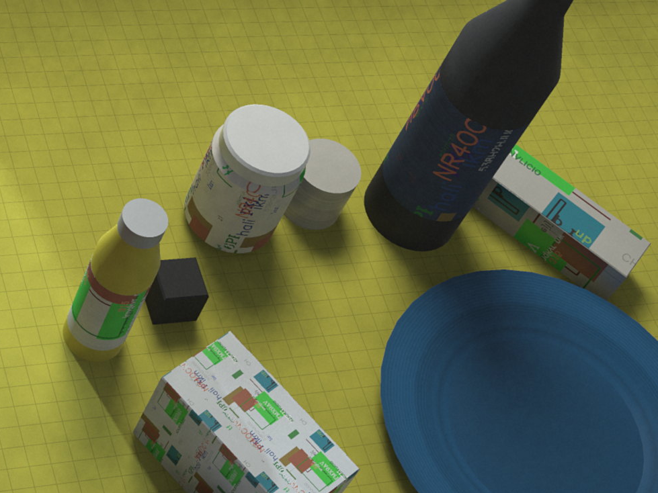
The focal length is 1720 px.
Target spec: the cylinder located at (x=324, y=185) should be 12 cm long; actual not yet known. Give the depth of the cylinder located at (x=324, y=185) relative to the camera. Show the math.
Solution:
Physical span ≈ 6.8 cm
Edge pixels: (310, 229), (340, 143)
Apparent span = √((340 - 310)² + (229 - 143)²) = 91 px
Distance from the camera = focal length · physical span / apparent span = 1720 · 6.8 / 91 = 128.5 cm
